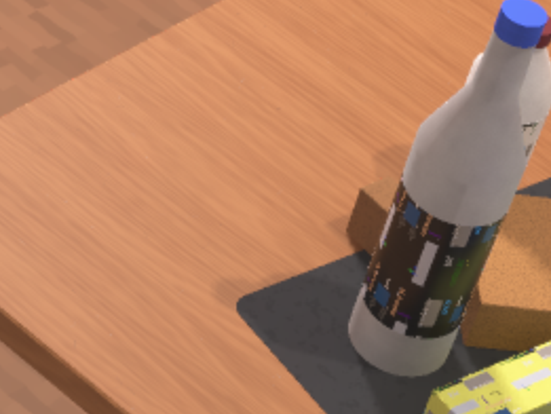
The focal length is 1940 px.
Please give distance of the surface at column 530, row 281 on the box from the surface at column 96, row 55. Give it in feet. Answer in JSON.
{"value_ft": 5.7}
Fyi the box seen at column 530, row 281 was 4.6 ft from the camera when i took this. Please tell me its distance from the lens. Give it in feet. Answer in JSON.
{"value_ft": 4.6}
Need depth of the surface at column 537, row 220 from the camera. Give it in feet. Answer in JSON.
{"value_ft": 4.8}
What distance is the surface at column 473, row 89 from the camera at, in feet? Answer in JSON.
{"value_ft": 4.1}
